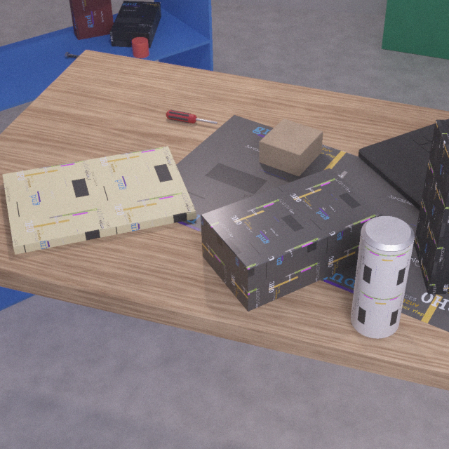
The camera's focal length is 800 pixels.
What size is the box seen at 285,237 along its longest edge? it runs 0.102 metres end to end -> 0.102 metres
